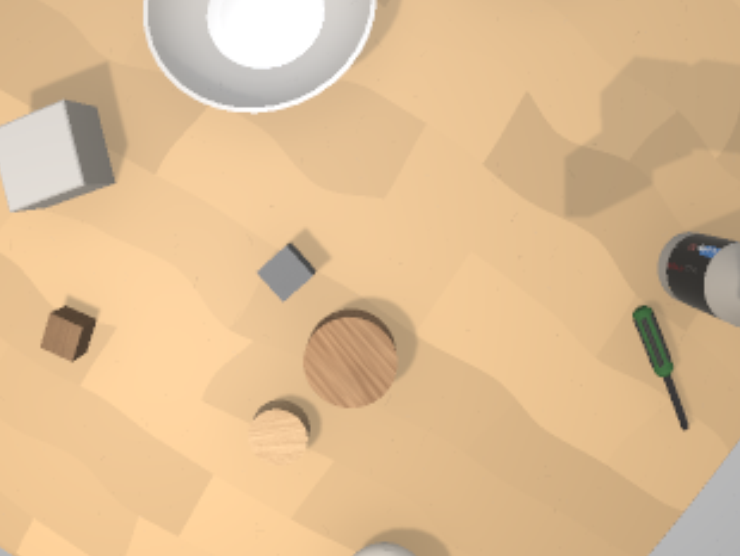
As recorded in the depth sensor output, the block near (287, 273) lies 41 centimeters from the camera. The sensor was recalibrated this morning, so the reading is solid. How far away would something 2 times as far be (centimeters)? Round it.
82 centimeters

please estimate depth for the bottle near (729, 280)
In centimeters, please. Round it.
34 centimeters

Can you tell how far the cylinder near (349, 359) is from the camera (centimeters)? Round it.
42 centimeters

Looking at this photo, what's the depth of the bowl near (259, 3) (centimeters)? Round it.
41 centimeters

